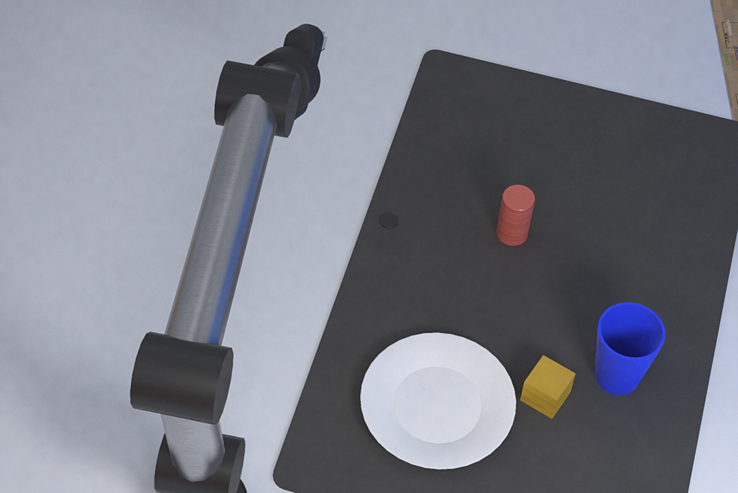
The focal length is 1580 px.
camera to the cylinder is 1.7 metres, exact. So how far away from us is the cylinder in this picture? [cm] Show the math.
Depth ≈ 170.0 cm, as given
There's nothing to calculate: the depth is 170.0 cm.
